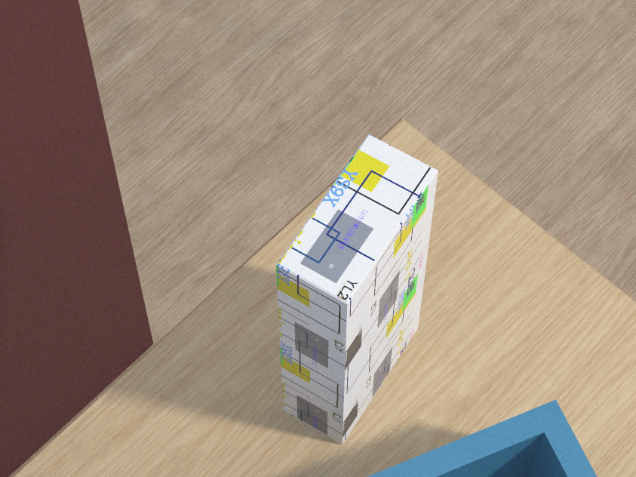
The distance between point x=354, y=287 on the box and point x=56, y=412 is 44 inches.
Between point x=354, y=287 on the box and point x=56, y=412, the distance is 44 inches.
